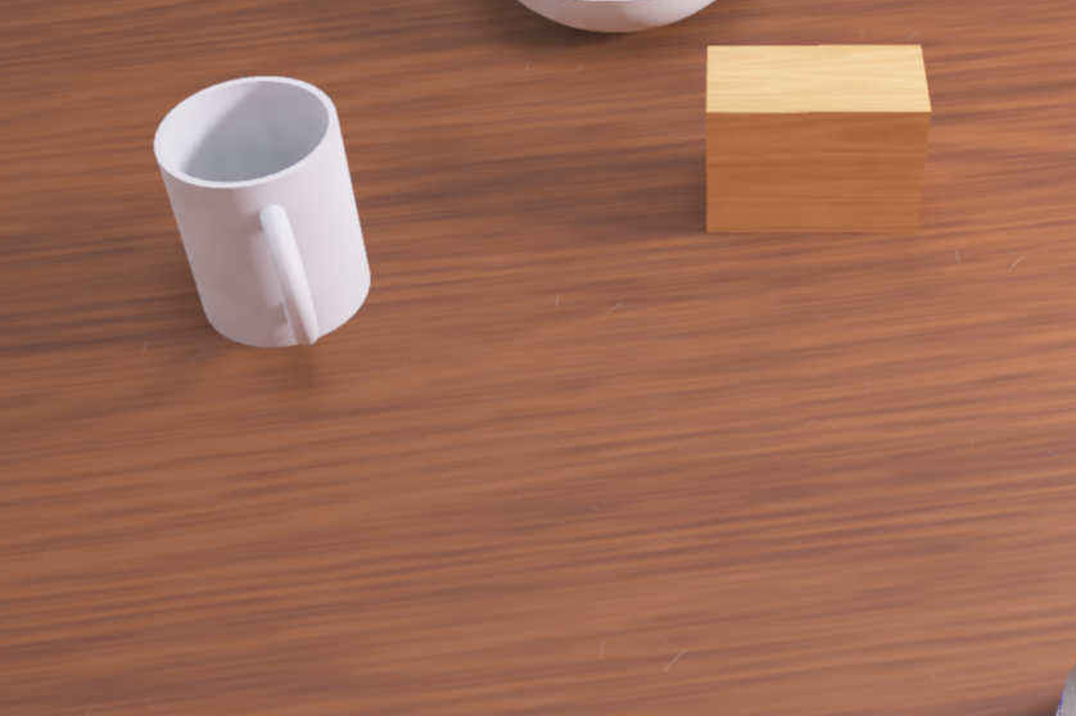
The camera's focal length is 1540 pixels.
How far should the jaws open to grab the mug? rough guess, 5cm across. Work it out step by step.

Depth ≈ 62.2 cm
Edge pixels: (180, 231), (352, 195)
Size in pixels = √((352 − 180)² + (231 − 195)²) = 176 px
Actual size = depth × size in pixels / focal length = 62.2 × 176 / 1540 = 7.1 cm
